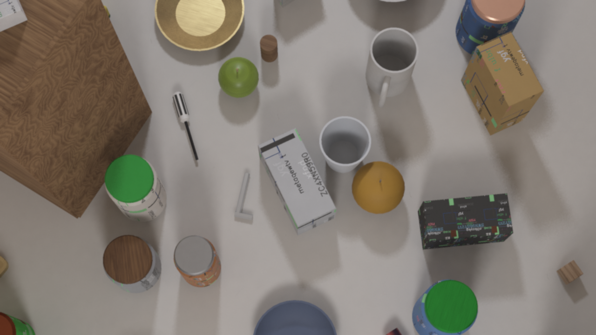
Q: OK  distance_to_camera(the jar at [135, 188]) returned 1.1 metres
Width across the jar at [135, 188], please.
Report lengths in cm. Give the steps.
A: Distance from the camera = 110.0 cm, as given
Opposite edges: (114, 202), (156, 174)
Size in the image = √((156 − 114)² + (202 − 174)²) = 50 px
Focal length ≈ 1020 px
Real size = distance from the camera × size in the image / focal length = 110.0 × 50 / 1020 = 5.4 cm
